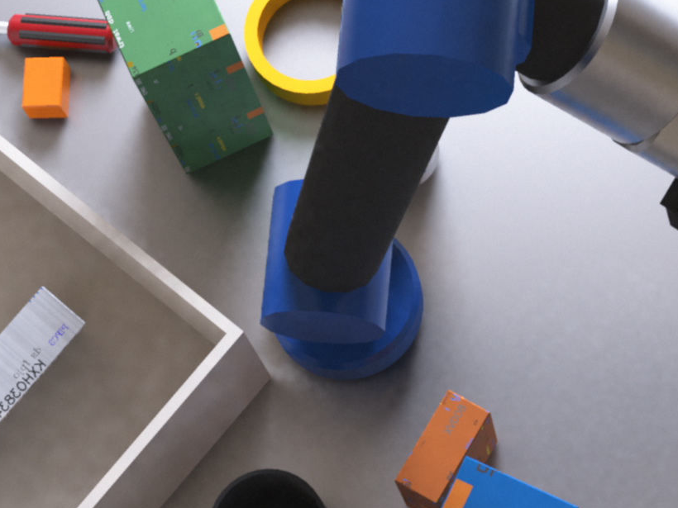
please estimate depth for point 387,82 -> Approx. 101.6 cm.
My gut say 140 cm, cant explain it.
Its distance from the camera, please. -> Approx. 101.6 cm.
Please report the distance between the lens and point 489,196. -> Approx. 157 cm.
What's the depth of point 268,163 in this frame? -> Approx. 159.6 cm.
